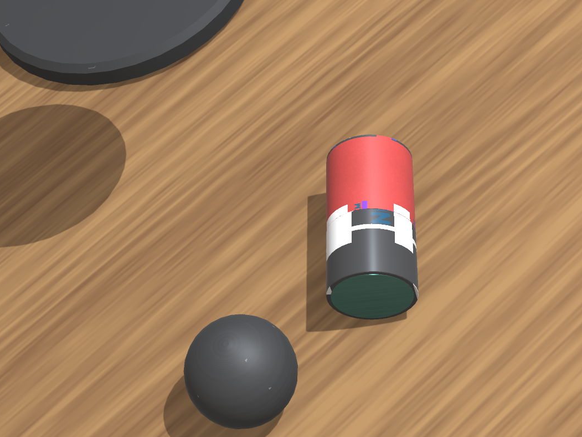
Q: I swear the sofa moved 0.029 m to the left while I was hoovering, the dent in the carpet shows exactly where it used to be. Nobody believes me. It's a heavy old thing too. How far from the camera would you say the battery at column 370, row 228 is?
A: 0.458 m
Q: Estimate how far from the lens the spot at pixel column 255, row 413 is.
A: 0.438 m
